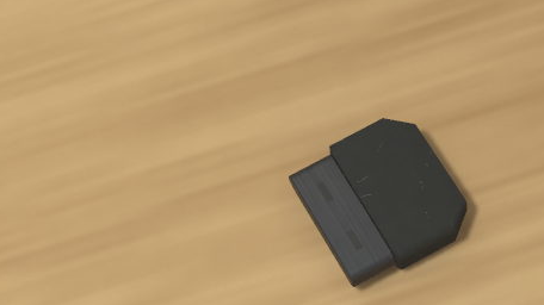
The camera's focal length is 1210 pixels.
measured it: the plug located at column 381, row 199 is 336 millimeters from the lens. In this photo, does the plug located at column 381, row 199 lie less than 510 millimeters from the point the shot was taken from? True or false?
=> True.
